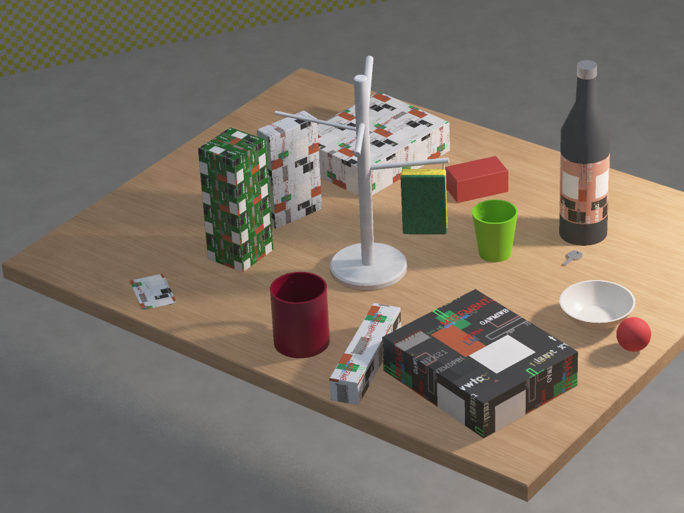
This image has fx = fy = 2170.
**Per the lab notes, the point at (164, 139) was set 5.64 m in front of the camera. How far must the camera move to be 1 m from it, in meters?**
4.64 m.

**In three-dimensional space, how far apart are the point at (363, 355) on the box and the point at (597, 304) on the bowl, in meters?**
0.4 m.

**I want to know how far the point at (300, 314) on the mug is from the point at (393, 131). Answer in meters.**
0.6 m.

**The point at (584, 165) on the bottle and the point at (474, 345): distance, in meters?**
0.42 m.

